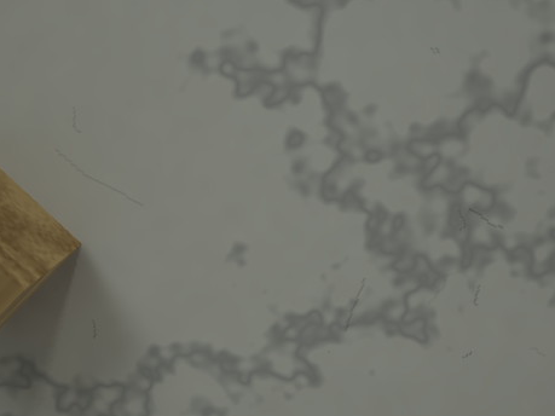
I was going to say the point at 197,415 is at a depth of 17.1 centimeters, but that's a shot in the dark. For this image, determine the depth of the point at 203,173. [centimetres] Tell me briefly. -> I'd estimate 15.4 centimeters.
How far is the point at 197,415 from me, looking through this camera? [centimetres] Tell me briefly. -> I'd estimate 16.8 centimeters.
